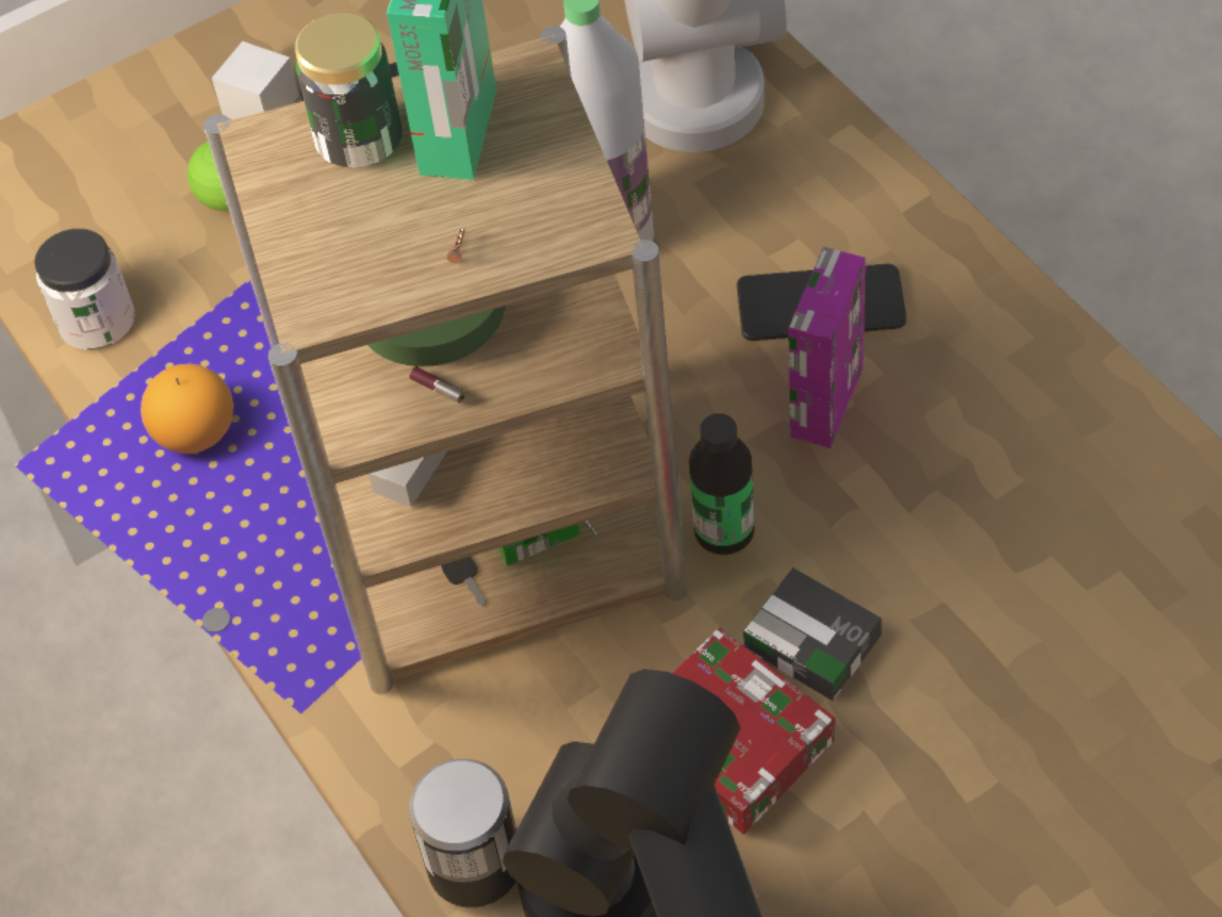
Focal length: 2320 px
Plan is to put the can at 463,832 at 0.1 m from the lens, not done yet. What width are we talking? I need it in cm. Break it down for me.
Depth ≈ 170.6 cm
Edge pixels: (419, 846), (513, 820)
Apparent span = √((513 - 419)² + (846 - 820)²) = 98 px
Physical span = depth · apparent span / focal length = 170.6 · 98 / 2320 = 7.2 cm
